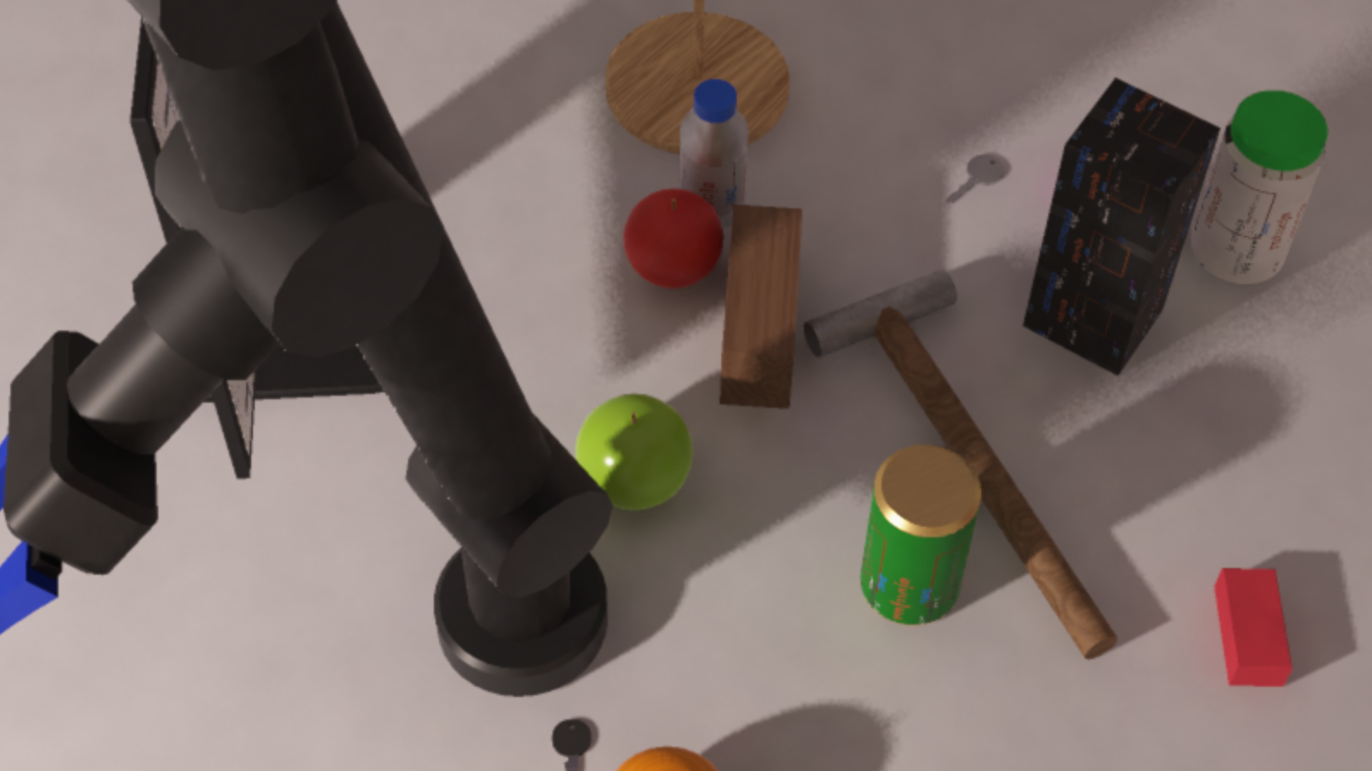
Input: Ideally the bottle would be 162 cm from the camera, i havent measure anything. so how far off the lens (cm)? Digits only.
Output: 152
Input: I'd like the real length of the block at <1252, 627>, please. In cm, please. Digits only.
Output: 8
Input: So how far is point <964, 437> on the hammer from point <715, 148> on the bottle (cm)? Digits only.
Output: 27
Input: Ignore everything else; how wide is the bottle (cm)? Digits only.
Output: 5
